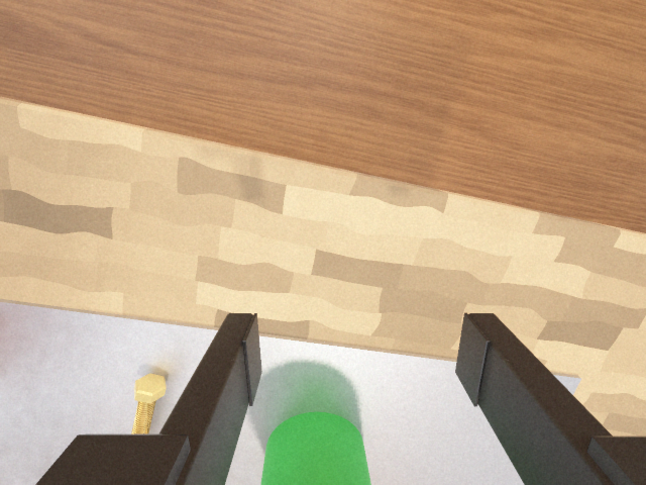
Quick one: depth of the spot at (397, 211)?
0.169m
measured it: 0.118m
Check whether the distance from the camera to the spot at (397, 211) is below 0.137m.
yes
